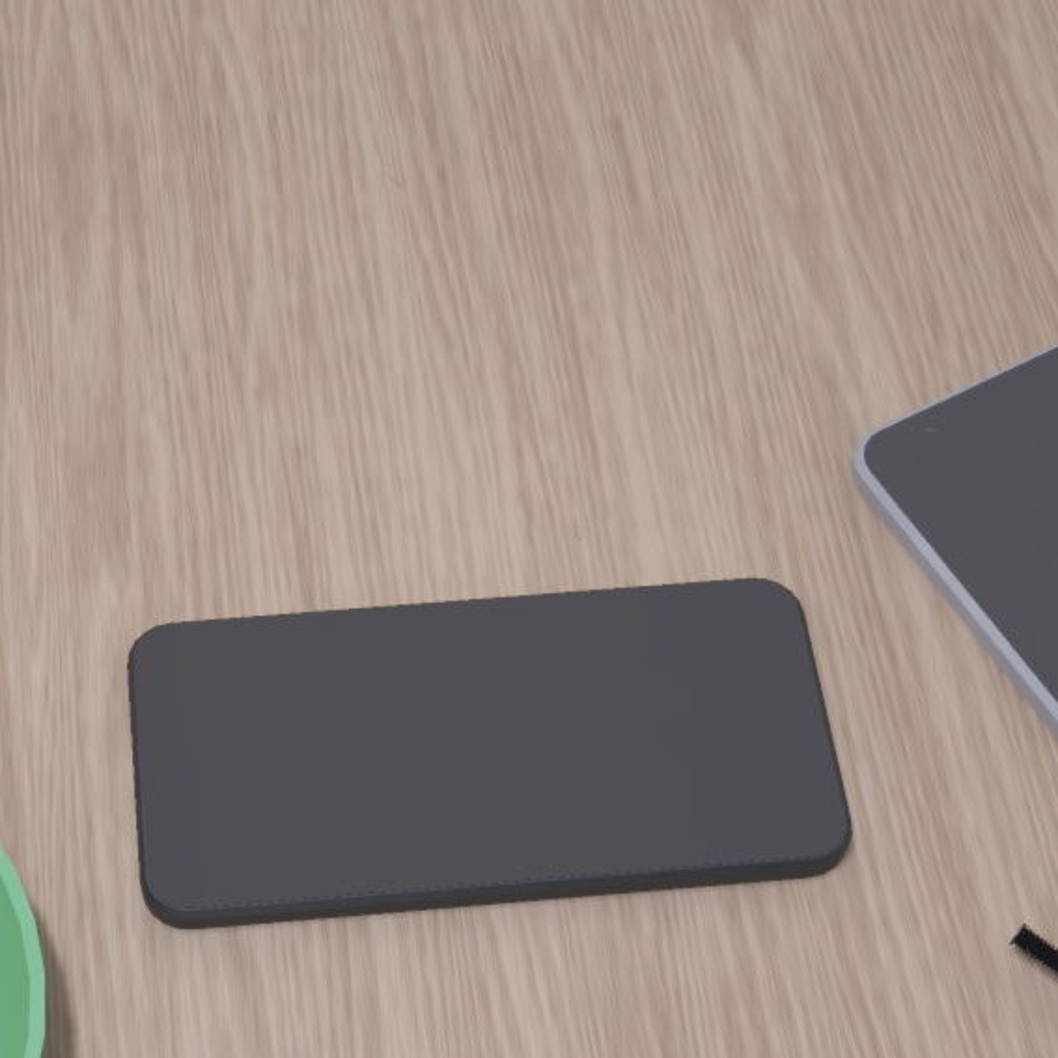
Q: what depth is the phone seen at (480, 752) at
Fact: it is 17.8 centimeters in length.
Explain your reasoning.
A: Physical size = 17.8 cm (given)
Edge pixels: (135, 779), (829, 724)
Size in pixels = √((829 − 135)² + (779 − 724)²) = 696 px
Focal length ≈ 2370 px
Depth = focal length × physical size / size in pixels = 2370 × 17.8 / 696 = 60.6 cm
